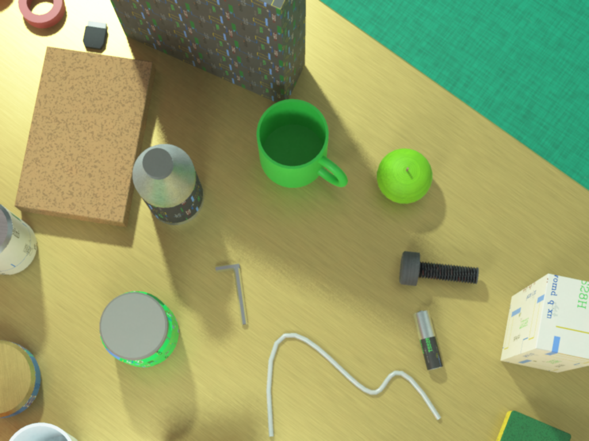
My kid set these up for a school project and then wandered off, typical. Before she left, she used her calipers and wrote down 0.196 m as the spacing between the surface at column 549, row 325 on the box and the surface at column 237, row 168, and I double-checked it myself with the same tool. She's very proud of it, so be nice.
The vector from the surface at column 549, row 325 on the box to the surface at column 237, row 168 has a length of 0.196 m.
